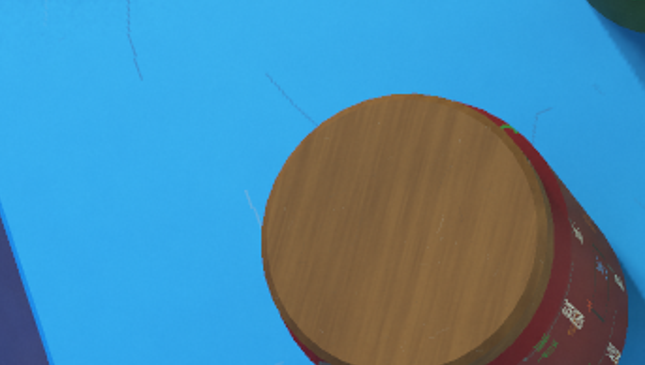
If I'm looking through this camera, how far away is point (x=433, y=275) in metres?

0.611 m

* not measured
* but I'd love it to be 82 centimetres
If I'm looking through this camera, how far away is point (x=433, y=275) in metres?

0.611 m

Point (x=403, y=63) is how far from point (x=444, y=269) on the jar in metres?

0.163 m

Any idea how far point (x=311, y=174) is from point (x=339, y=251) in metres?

0.02 m

